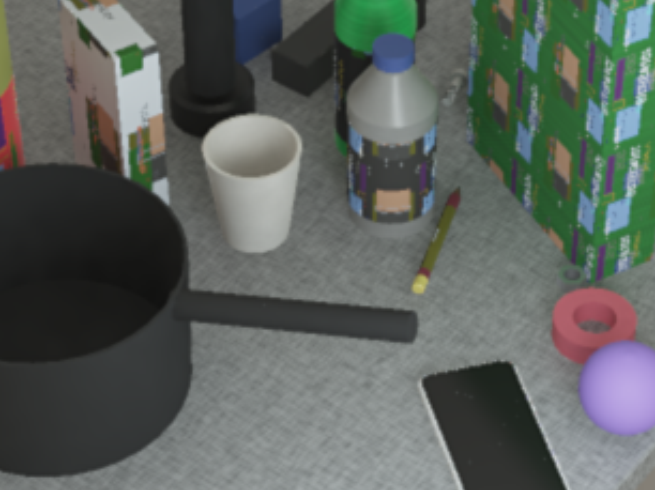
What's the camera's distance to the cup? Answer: ~1.74 meters.
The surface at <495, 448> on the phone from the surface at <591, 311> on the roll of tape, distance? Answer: ~0.15 meters.
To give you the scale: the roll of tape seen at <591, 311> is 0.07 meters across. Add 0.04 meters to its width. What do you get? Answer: 0.11 meters.
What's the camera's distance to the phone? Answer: ~1.82 meters.
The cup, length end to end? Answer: ~0.11 meters.
